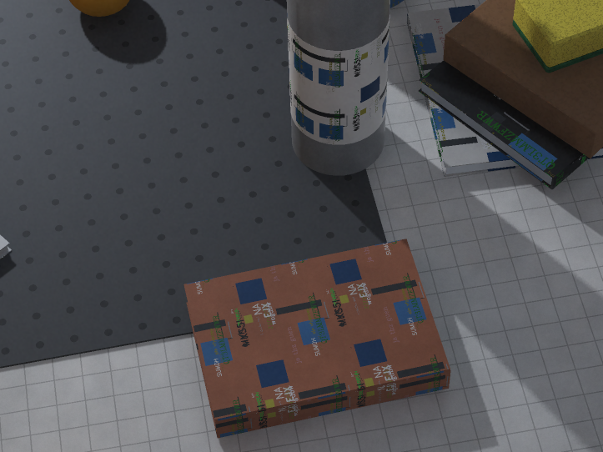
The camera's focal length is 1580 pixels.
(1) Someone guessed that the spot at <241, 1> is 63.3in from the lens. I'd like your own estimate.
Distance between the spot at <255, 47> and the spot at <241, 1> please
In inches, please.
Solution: approx 2.2in
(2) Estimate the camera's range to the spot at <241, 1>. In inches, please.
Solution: It's roughly 54.2in from the lens.
